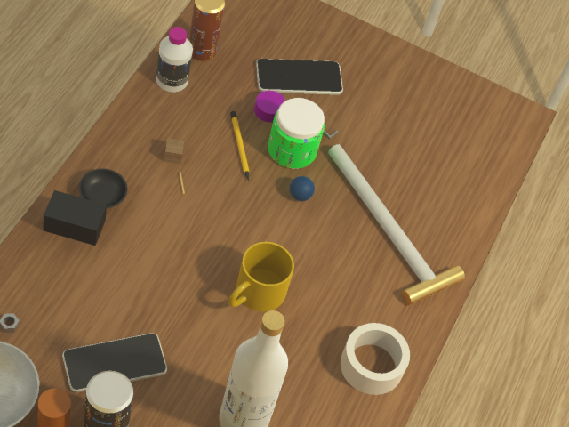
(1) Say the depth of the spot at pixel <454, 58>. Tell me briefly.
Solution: I'd estimate 3.39 m.
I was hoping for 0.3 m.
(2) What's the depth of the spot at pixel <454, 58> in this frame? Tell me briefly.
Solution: 3.39 m.
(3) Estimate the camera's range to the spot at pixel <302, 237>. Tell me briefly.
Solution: 2.19 m or so.
